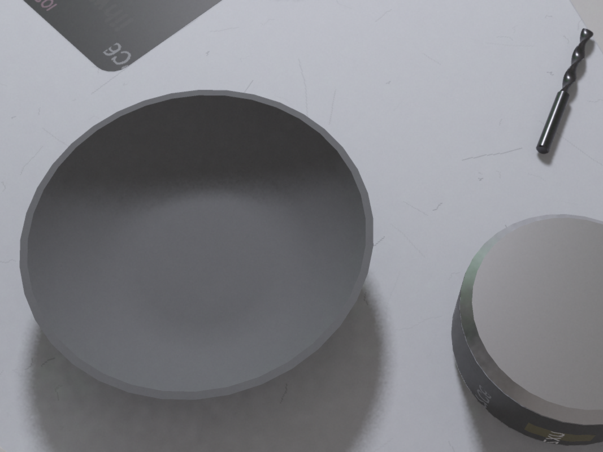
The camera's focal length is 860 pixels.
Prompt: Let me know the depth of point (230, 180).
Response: Roughly 383 millimeters.

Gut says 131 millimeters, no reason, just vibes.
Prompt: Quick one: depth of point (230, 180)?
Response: 383 millimeters or so.

